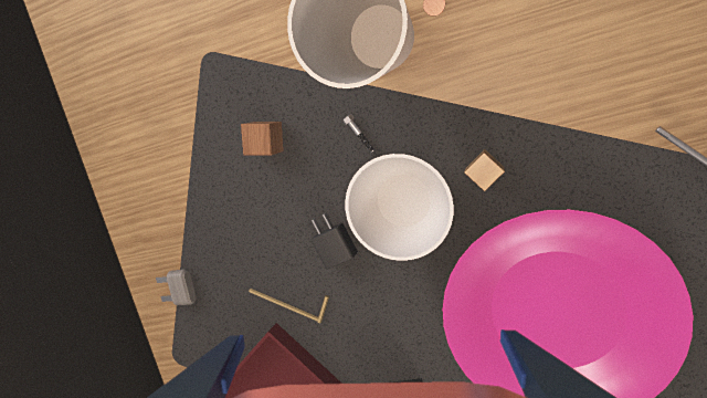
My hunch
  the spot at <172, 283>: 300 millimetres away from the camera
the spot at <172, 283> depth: 530 millimetres
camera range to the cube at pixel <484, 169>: 406 millimetres
